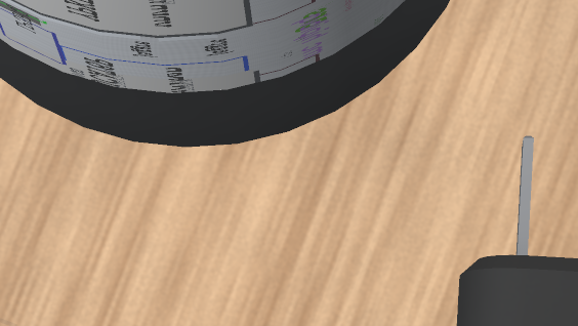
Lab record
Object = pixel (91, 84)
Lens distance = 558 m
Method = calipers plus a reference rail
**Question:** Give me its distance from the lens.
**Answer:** I think there's been a mix-up: it looks like 558 mm, not 558 m.

